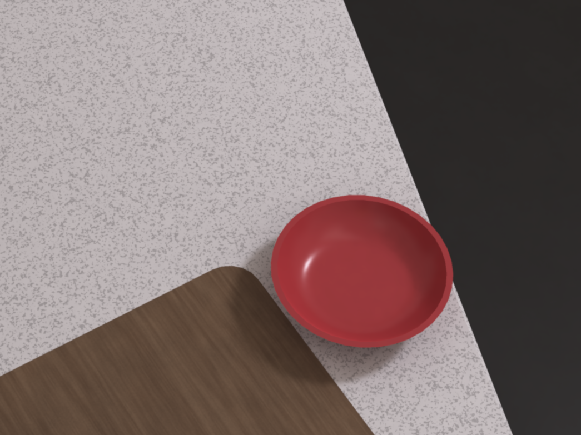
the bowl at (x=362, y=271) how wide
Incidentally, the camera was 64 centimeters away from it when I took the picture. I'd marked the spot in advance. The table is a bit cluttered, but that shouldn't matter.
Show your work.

Depth ≈ 64.0 cm (given)
Endpoints: (271, 271), (452, 271)
Apparent span = 452 − 271 = 181 px
Focal length ≈ 1400 px
Real span = depth × apparent span / focal length = 64.0 × 181 / 1400 = 8.3 cm
